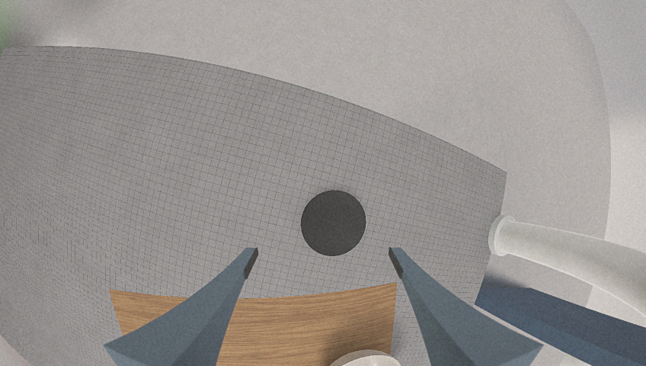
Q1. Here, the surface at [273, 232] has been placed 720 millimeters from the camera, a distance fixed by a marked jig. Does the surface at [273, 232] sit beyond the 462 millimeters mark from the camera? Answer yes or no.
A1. Yes

